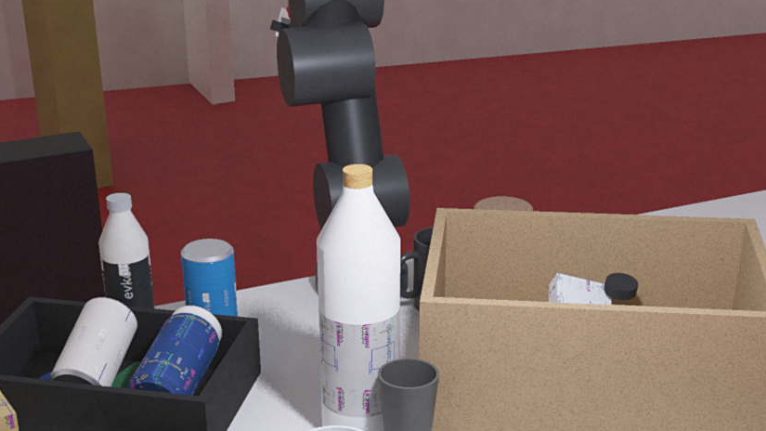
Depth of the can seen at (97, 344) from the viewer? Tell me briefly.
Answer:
1.43 metres from the camera.
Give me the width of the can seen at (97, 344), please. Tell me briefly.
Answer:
Around 0.07 metres across.
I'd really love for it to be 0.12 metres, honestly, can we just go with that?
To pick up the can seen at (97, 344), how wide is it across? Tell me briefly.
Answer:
0.07 metres
